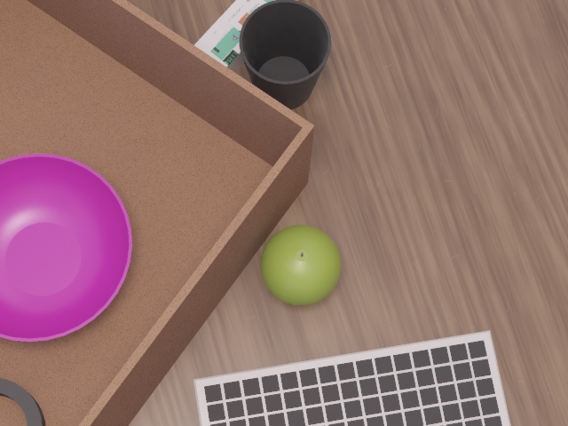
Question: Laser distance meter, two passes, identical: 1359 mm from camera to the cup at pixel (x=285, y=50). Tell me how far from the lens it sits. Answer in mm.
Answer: 1359

